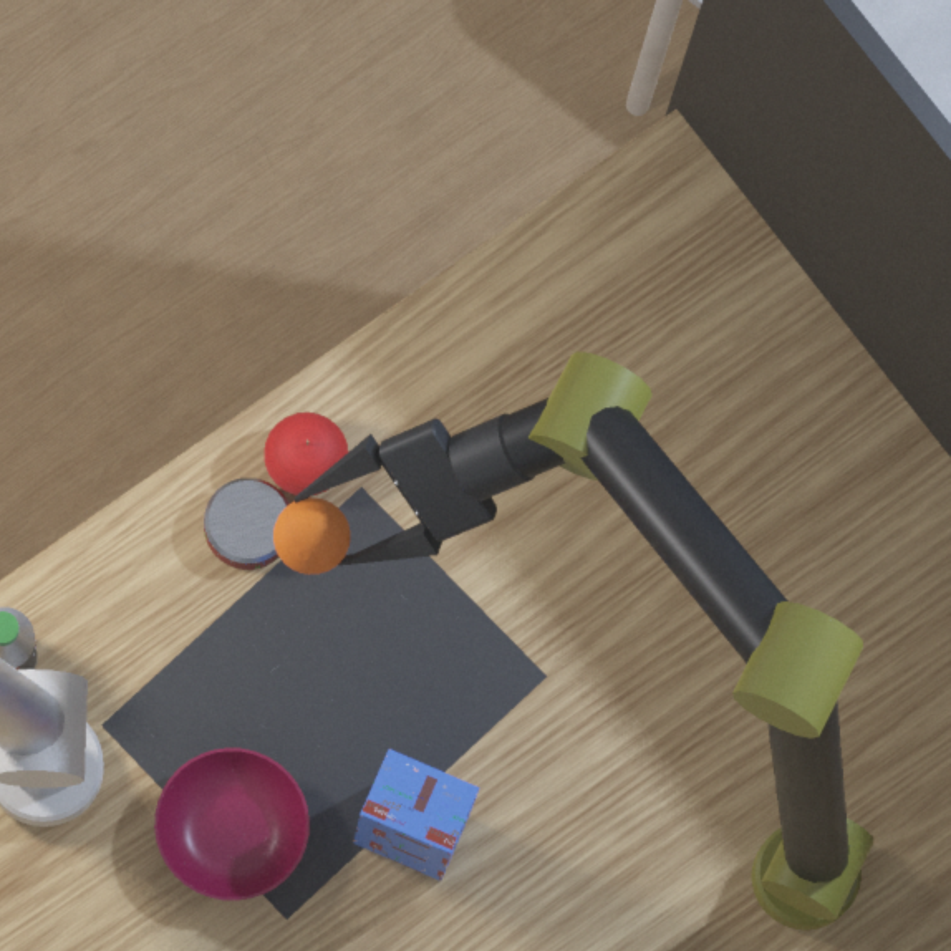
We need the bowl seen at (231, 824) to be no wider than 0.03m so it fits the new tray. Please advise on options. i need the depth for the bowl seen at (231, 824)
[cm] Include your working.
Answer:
True span ~ 14.3 cm
Edge pixels: (164, 857), (299, 790)
Span in the image = sqrt((299 - 164)**2 + (857 - 790)**2) = 151 px
Focal length ~ 4510 px
Depth = focal length * true span / span in the image = 4510 * 14.3 / 151 = 427.1 cm
